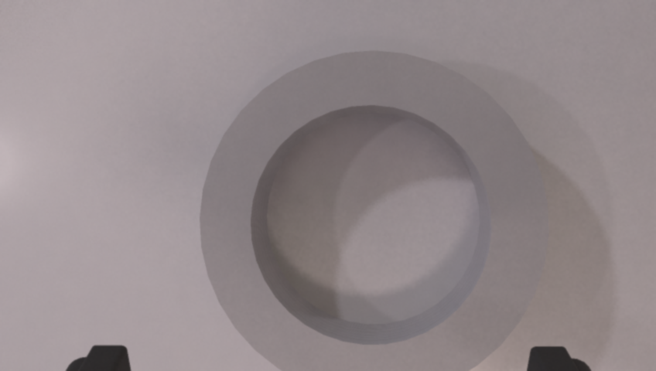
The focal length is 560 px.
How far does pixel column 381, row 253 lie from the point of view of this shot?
About 201mm from the camera.

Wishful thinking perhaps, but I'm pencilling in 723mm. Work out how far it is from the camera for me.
About 201mm.

